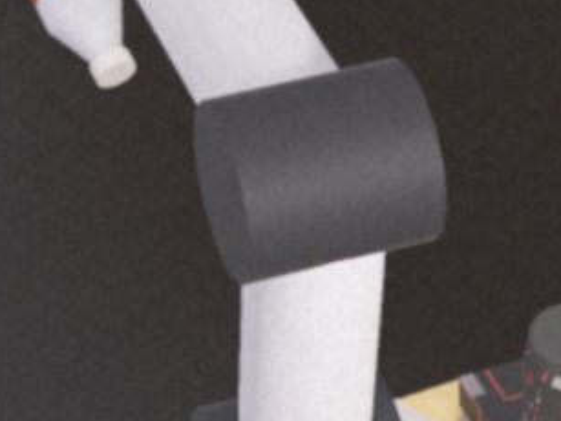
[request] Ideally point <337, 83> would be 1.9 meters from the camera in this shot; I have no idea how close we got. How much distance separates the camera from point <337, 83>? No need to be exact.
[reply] Point <337, 83> sits 1.7 meters from the camera.
